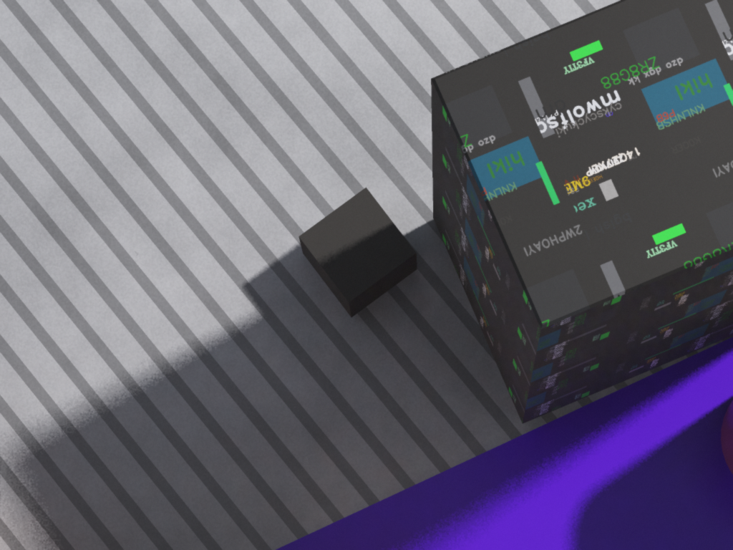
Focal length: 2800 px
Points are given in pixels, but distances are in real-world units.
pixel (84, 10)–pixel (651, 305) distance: 9.9 inches.
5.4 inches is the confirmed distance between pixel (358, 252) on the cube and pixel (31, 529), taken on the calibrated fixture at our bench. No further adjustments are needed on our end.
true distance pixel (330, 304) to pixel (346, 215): 1.4 inches.
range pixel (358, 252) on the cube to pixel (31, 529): 5.4 inches.
